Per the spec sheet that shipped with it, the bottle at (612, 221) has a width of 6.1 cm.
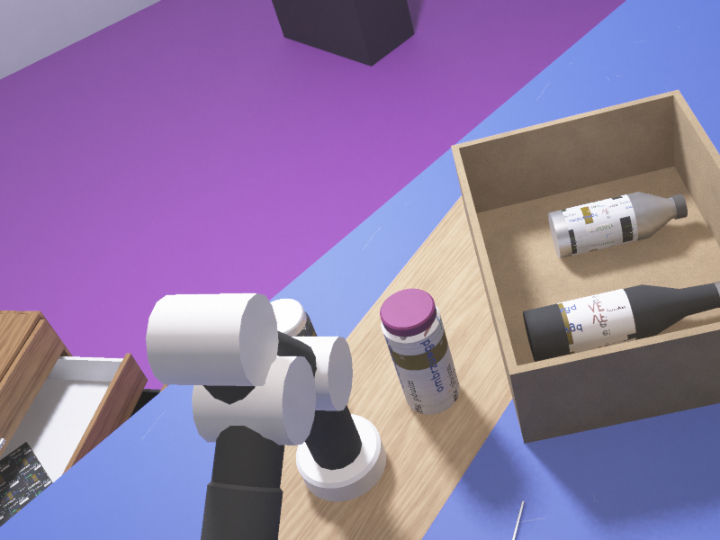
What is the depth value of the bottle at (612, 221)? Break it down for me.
Real size ≈ 6.1 cm, as given
Edge pixels: (613, 197), (624, 243)
Size in pixels = √((624 - 613)² + (243 - 197)²) = 47 px
Focal length ≈ 900 px
Depth = focal length · real size / size in pixels = 900 · 6.1 / 47 = 116.8 cm
